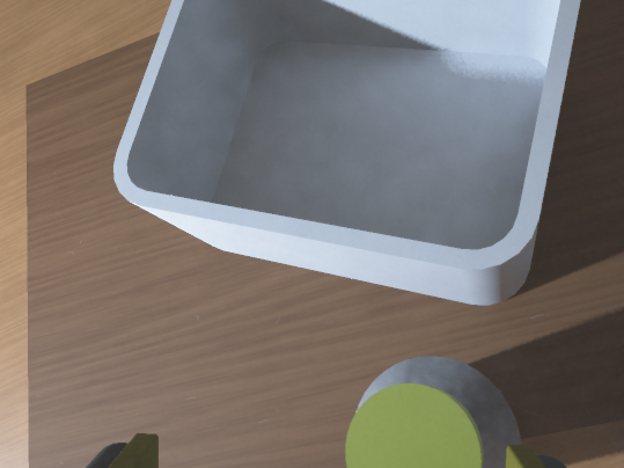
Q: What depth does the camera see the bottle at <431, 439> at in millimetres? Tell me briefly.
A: Depth: 122 millimetres.
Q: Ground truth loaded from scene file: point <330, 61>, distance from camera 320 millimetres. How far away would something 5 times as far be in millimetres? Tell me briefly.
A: Going by the figure you gave, it's 1600 millimetres.
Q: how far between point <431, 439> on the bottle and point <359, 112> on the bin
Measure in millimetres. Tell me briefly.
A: Straight line: 213 millimetres.
